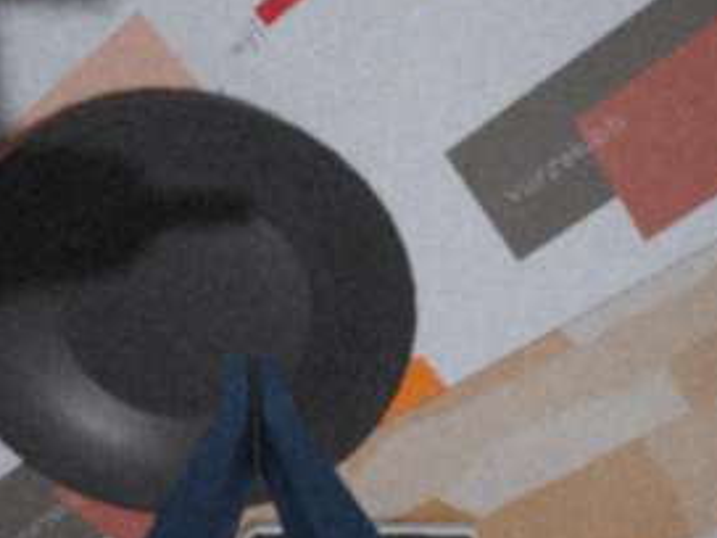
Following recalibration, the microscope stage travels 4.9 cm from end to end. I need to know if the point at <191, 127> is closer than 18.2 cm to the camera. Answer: no
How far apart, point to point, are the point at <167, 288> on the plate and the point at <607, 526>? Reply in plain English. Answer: About 32.4 cm, straight-line.
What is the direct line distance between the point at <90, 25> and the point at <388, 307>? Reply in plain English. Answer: Estimated: 19.4 cm.
